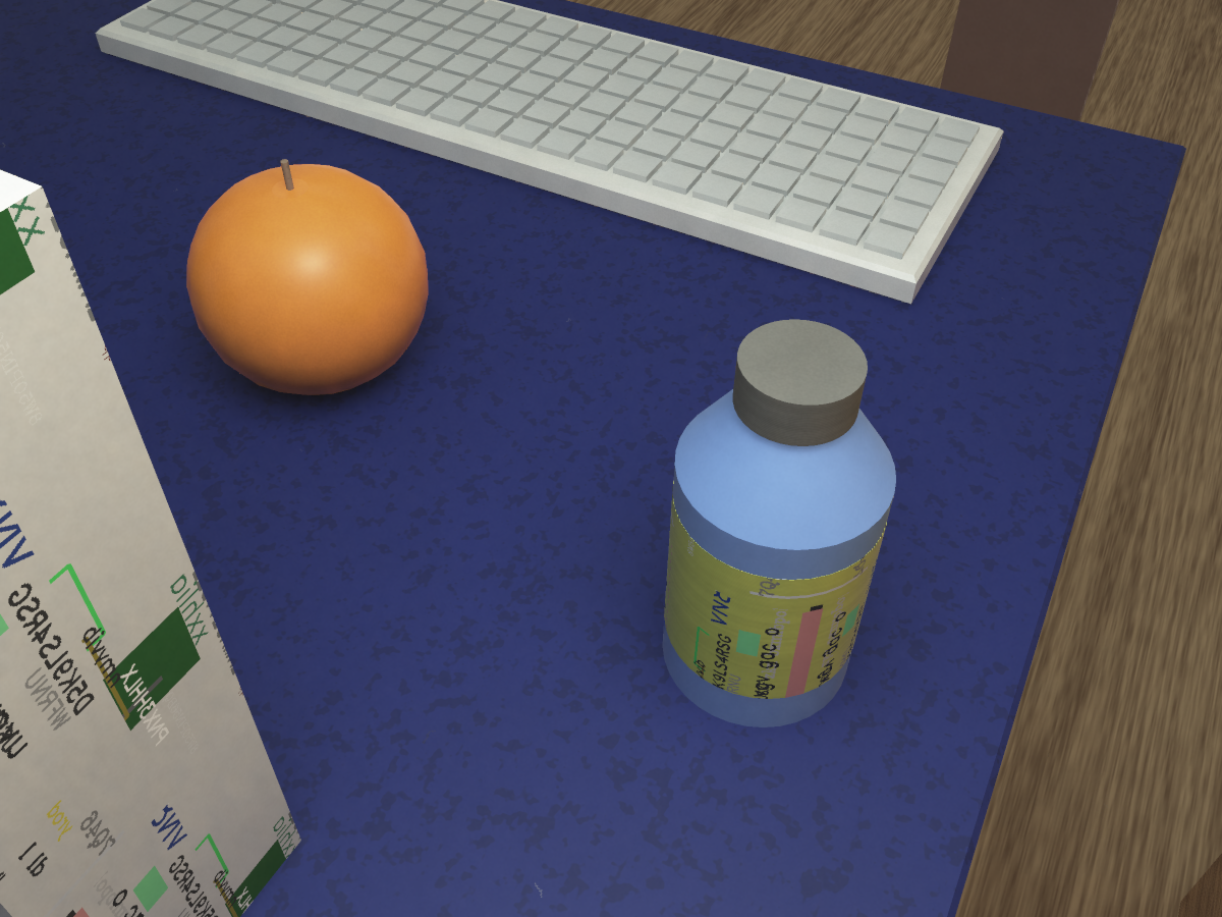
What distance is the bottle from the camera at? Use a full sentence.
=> Measured from the camera, the bottle is 27.5 cm away.
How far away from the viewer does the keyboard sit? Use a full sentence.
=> The distance from the camera to the keyboard is 53 cm.
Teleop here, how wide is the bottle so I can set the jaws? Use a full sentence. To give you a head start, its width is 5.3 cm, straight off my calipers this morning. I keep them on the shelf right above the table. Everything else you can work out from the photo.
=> Edge to edge, the bottle spans 5.3 cm.
